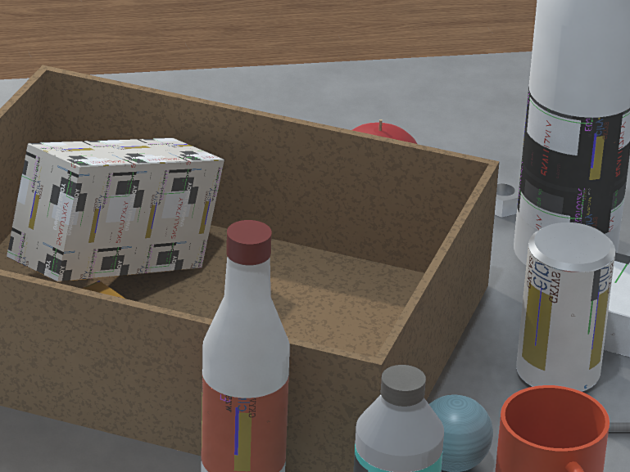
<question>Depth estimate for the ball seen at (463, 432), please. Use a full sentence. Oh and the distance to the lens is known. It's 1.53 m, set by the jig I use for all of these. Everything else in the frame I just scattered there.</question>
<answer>The ball seen at (463, 432) is at a depth of 1.53 m.</answer>
